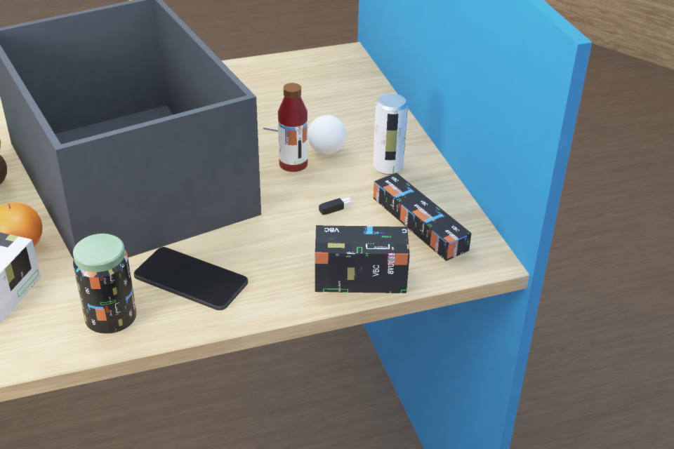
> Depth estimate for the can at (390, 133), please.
about 1.56 m
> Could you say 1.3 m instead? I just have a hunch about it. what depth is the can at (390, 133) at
about 1.56 m
